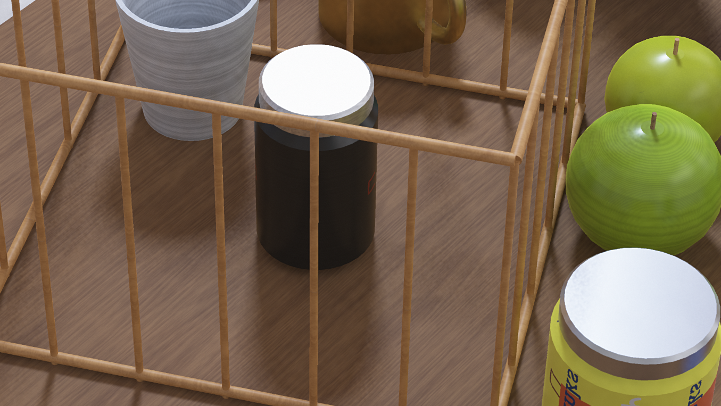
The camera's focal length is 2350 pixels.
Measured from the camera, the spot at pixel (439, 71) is 1373 mm away.
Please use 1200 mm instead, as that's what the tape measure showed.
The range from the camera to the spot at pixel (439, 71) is 1200 mm.
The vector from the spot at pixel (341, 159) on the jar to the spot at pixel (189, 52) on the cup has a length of 109 mm.
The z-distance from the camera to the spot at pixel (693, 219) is 1067 mm.
